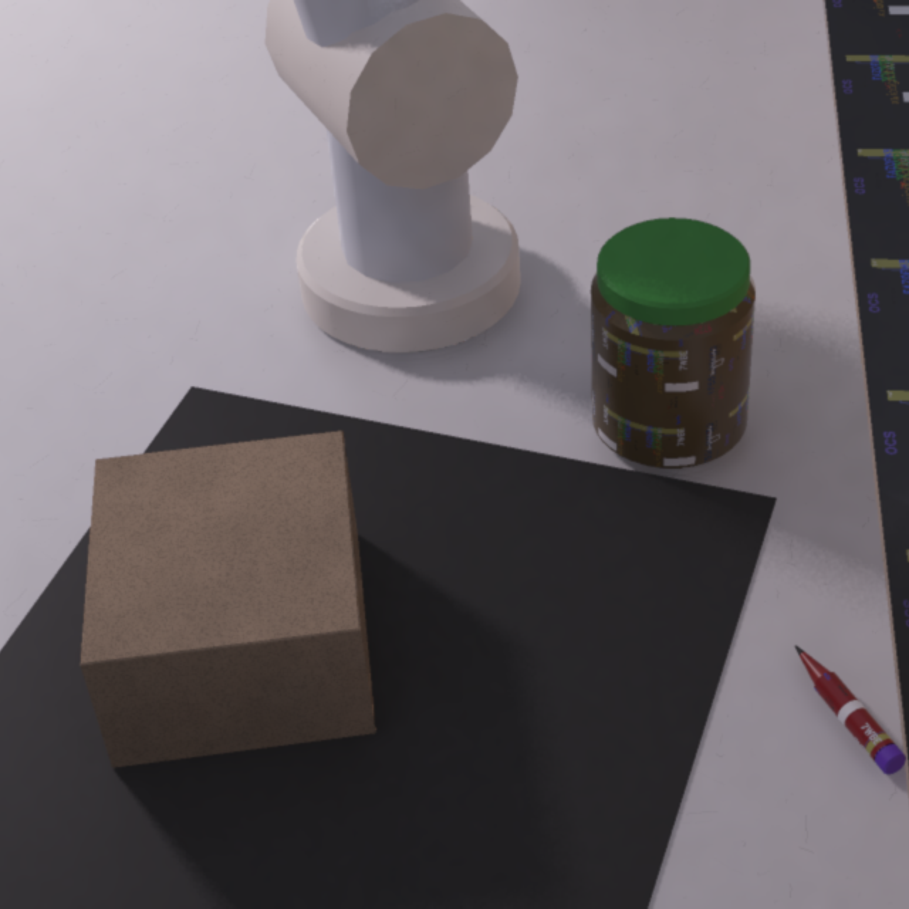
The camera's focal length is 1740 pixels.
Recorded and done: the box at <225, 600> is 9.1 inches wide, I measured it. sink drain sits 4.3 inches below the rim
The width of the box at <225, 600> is 9.1 inches.
